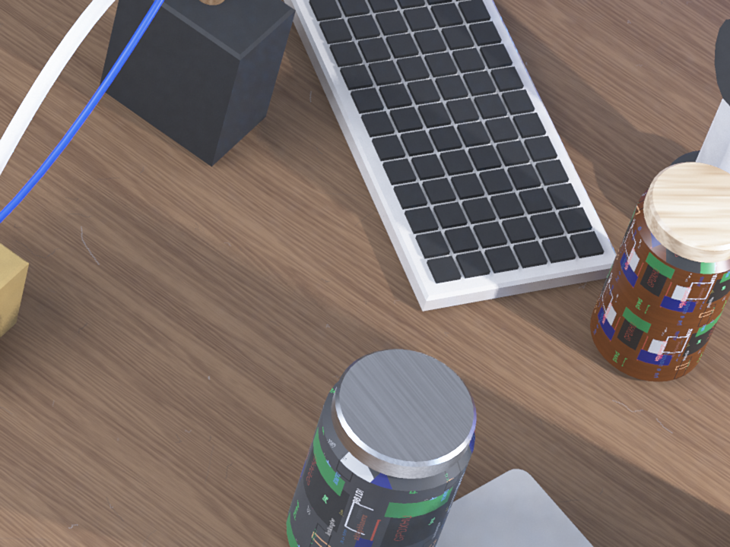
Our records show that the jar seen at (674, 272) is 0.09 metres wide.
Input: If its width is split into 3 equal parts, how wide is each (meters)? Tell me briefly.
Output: It works out to 0.03 metres.
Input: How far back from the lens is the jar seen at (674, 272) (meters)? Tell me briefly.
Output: 2.72 metres.
